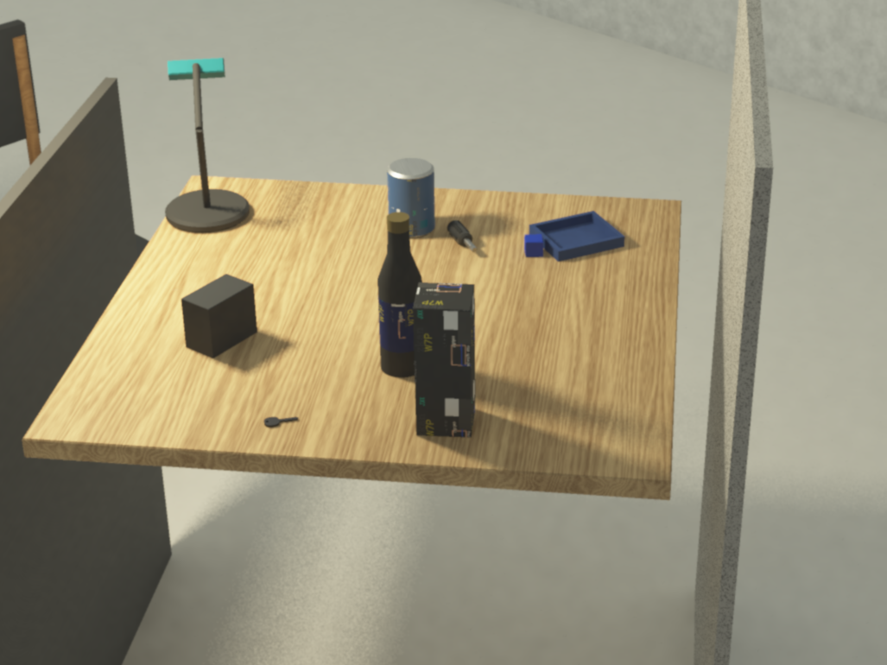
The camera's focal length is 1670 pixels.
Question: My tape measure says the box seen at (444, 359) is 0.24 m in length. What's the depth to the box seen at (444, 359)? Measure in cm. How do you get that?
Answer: Actual size ~ 24.0 cm (your figure)
Opposite edges: (443, 283), (443, 436)
Size in the image = 436 - 283 = 153 px
Depth = focal length * actual size / size in the image = 1670 * 24.0 / 153 = 262.0 cm
